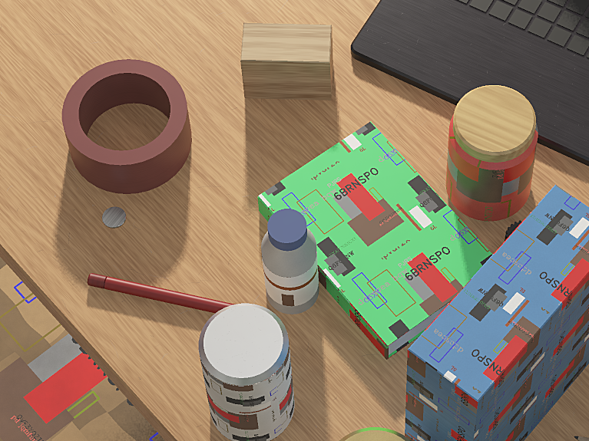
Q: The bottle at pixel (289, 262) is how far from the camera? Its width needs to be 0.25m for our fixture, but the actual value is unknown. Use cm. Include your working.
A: True size ≈ 4.2 cm
Edge pixels: (262, 263), (317, 259)
Size in pixels = √((317 - 262)² + (263 - 259)²) = 55 px
Focal length ≈ 1920 px
Distance = focal length · true size / size in pixels = 1920 · 4.2 / 55 = 146.6 cm
